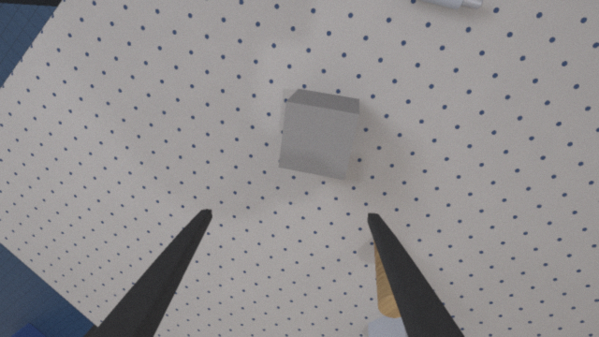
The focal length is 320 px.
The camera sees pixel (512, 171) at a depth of 21.5 cm.
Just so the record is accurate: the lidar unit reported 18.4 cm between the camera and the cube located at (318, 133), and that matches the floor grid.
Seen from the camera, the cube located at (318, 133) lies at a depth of 18.4 cm.
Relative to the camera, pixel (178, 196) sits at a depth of 27 cm.
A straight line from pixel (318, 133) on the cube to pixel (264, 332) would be 23.2 cm long.
